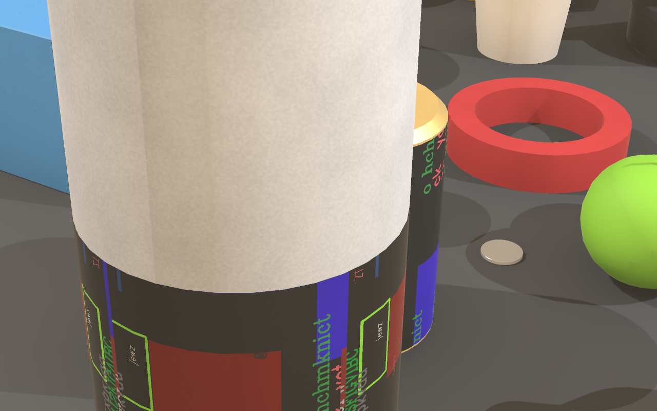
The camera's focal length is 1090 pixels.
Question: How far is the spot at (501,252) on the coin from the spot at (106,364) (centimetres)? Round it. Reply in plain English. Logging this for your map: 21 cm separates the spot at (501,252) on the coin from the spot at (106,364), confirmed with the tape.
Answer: I get 21 cm.

